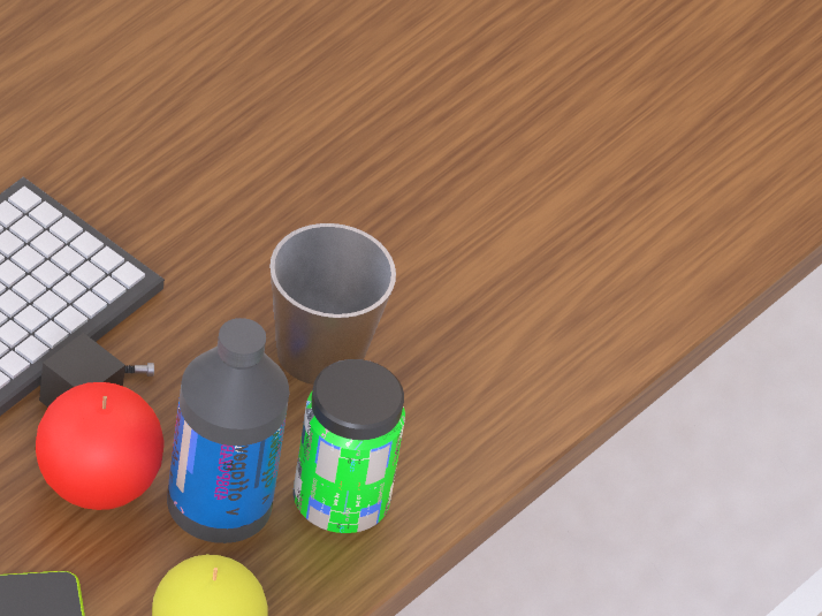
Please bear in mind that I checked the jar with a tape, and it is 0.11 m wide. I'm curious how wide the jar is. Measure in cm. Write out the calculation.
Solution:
Physical size = 11.0 cm (as stated)
There's nothing to calculate: the width is 11.0 cm.
